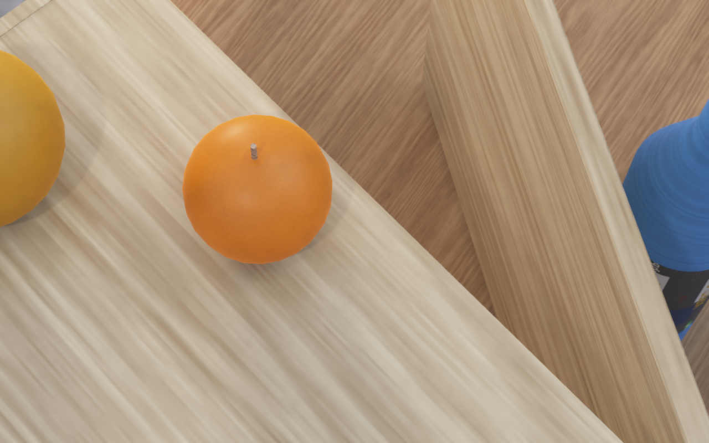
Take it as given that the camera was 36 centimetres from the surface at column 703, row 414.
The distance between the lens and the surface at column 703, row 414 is 36 centimetres.
